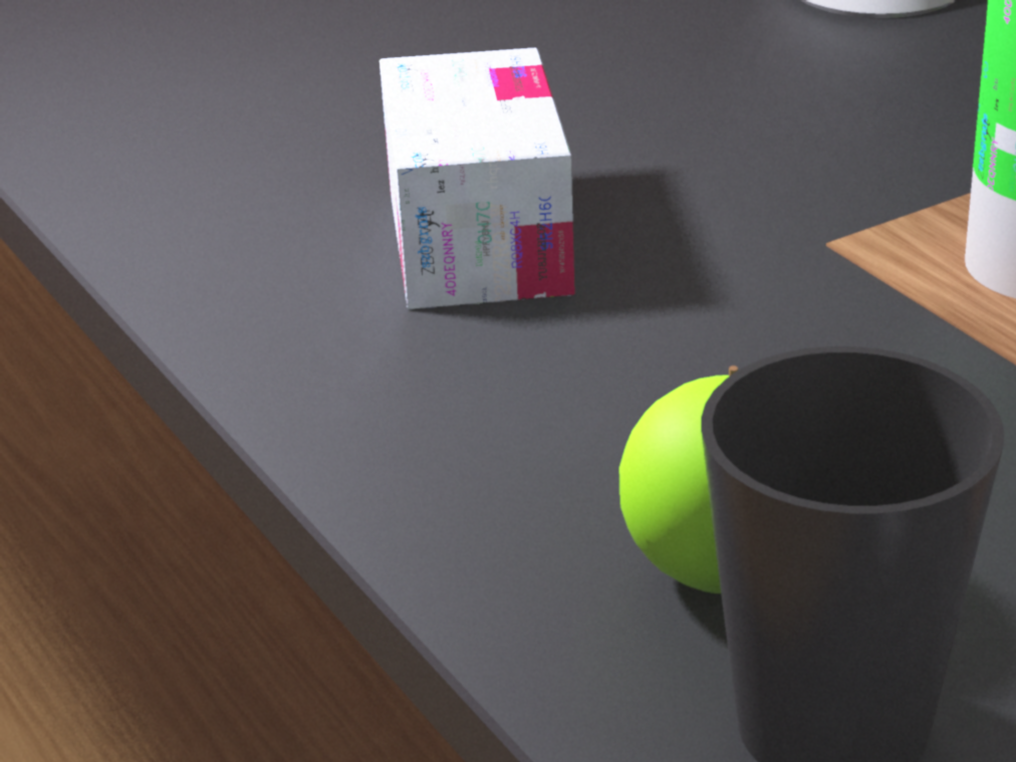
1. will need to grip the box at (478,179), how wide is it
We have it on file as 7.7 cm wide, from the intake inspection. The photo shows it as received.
7.7 cm.
